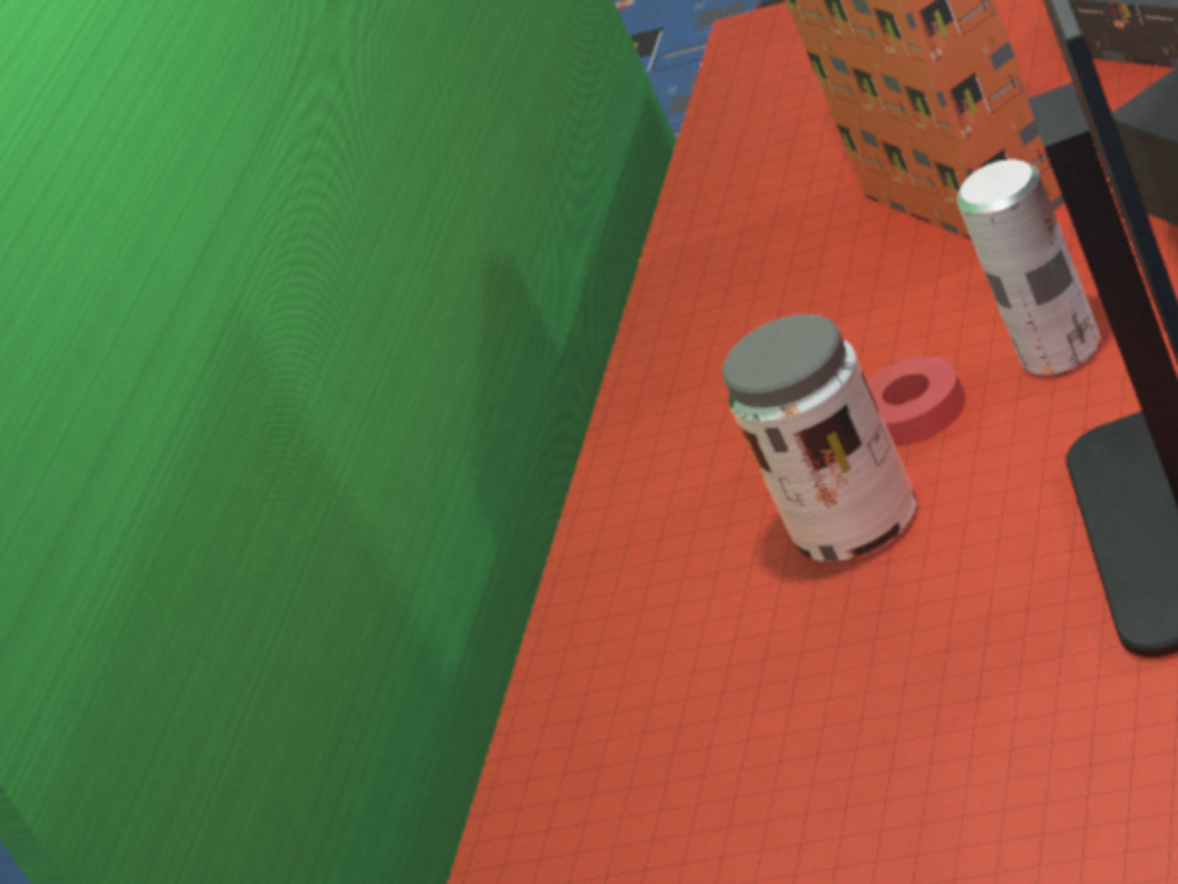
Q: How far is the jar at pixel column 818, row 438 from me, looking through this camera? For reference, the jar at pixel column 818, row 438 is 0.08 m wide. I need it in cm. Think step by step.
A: Actual size = 8.0 cm, as given
Edge pixels: (758, 465), (879, 411)
Size in pixels = √((879 − 758)² + (465 − 411)²) = 133 px
Focal length ≈ 3050 px
Distance = focal length × actual size / size in pixels = 3050 × 8.0 / 133 = 183.5 cm
